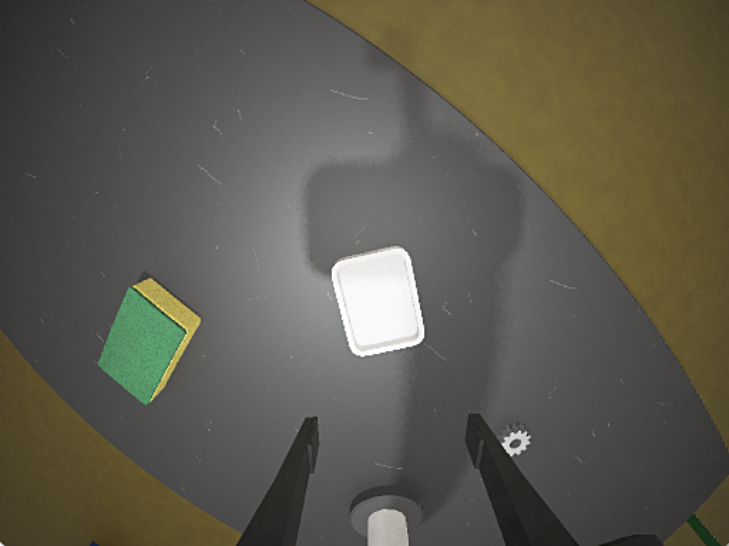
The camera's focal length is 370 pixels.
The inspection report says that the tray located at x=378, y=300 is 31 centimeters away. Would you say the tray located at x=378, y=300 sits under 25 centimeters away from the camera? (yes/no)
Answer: no
